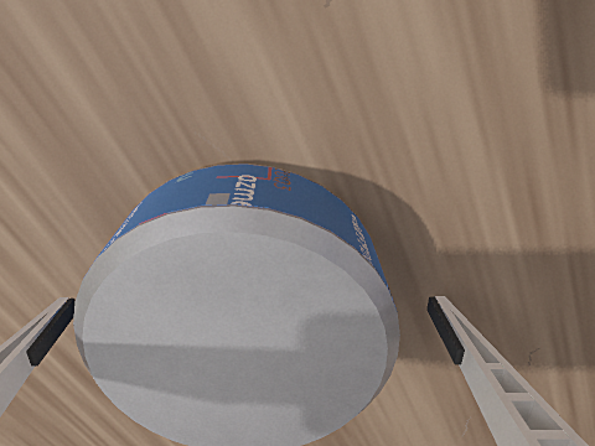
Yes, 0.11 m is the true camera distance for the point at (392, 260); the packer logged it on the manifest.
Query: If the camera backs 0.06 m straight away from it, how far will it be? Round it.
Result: It works out to 0.17 m.
